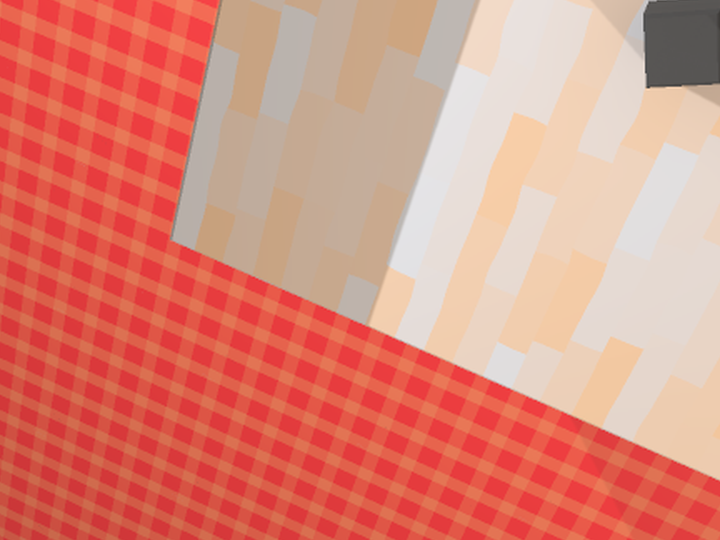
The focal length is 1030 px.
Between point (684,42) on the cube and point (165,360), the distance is 149 centimetres.
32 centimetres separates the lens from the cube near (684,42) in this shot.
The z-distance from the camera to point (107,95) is 154 centimetres.
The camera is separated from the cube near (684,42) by 32 centimetres.
